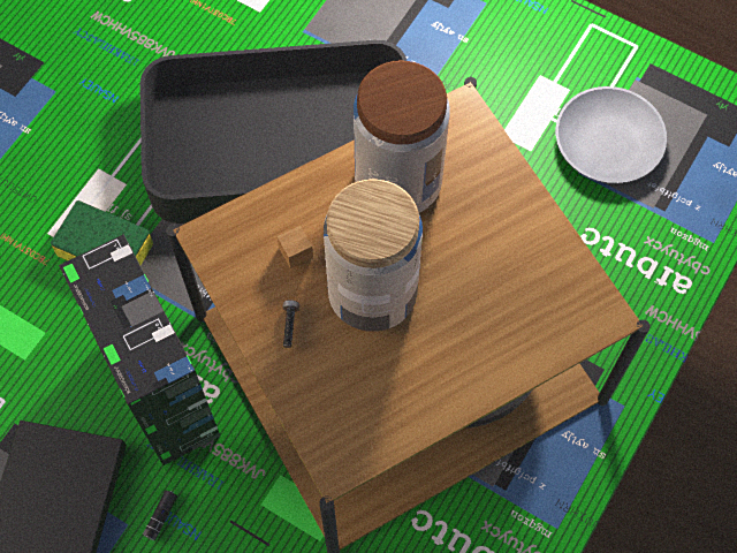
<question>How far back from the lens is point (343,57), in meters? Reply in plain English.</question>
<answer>The camera is 1.441 m from point (343,57).</answer>
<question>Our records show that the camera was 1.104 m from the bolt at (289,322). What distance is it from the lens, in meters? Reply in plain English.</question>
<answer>It's 1.104 m away.</answer>
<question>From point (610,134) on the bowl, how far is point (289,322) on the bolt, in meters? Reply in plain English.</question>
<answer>It comes to 0.527 m.</answer>
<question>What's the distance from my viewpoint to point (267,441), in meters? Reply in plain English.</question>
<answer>The depth is 1.294 m.</answer>
